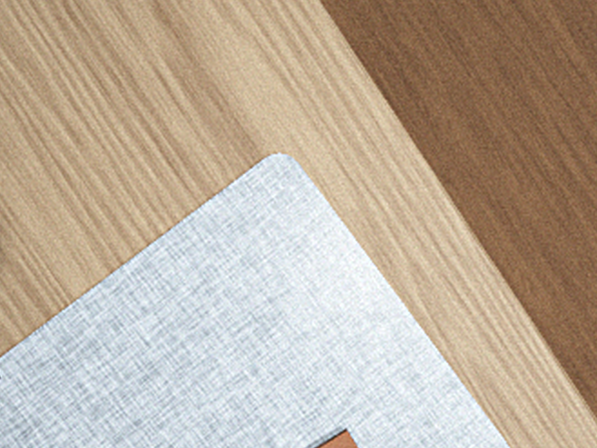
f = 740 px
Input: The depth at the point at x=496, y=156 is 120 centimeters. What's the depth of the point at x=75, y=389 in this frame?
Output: 36.8 centimeters.
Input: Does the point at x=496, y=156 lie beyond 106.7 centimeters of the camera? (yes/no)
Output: Yes.
